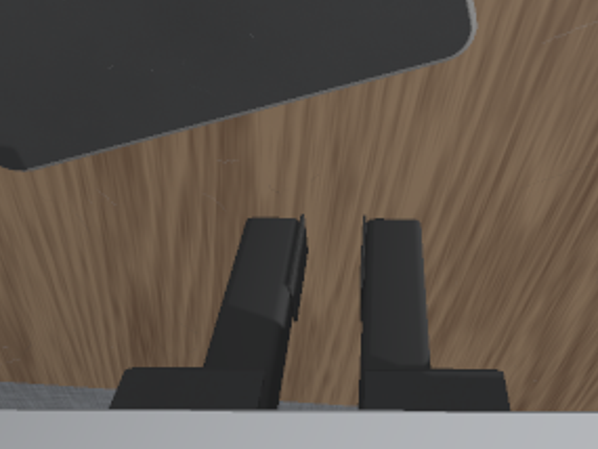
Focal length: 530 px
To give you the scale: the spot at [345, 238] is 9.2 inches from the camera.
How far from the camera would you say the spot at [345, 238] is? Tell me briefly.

The camera is separated from the spot at [345, 238] by 9.2 inches.

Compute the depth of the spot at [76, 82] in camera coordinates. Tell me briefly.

The depth of the spot at [76, 82] is 7.2 inches.

